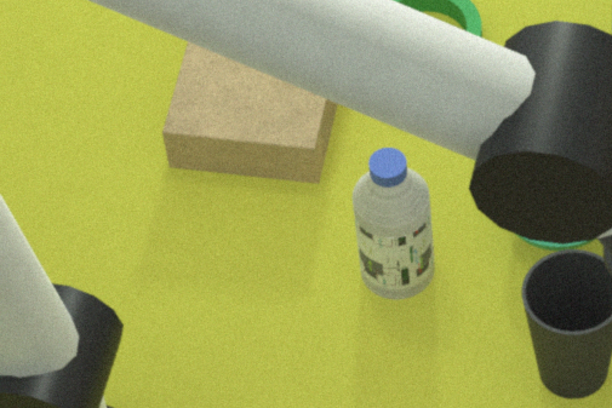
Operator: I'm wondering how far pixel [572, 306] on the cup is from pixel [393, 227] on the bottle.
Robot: 0.16 meters.
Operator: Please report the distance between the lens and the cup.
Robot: 2.22 meters.
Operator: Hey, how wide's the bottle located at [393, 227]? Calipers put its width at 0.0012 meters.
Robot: Roughly 0.06 meters. The 0.0012 meters figure must have the wrong number or unit.
